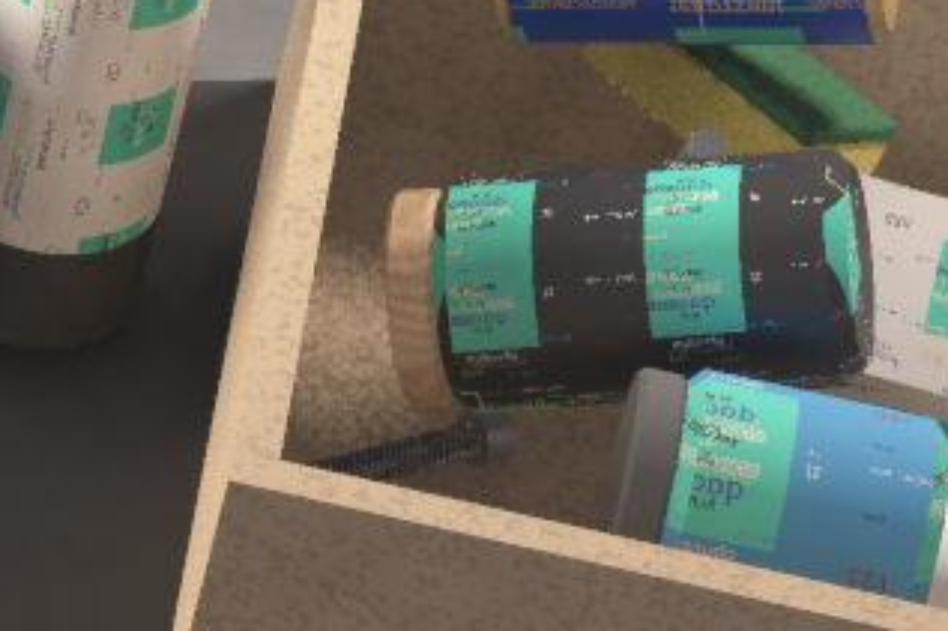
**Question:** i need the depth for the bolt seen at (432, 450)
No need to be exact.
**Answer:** 2.7 metres

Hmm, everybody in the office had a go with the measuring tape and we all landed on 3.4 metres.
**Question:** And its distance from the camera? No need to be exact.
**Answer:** 3.4 metres

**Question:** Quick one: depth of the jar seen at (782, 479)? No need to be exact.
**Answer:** 3.2 metres

